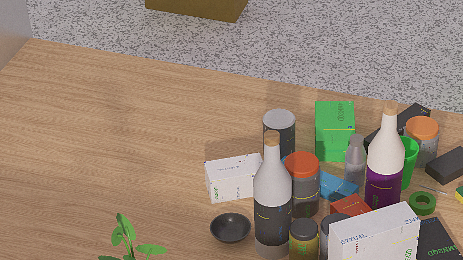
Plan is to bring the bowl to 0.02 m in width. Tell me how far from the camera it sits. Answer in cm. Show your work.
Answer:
True size ≈ 8.5 cm
Endpoints: (210, 228), (250, 228)
Size in the image = 250 − 210 = 40 px
Focal length ≈ 960 px
Distance = focal length × true size / size in the image = 960 × 8.5 / 40 = 204.0 cm
